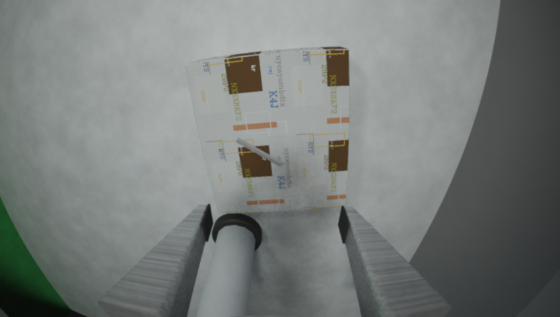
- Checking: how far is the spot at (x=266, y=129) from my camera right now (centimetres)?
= 31.4
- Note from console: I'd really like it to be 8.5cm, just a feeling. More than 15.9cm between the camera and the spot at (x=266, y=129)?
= Yes
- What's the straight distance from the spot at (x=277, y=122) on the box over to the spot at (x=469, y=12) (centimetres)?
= 33.5
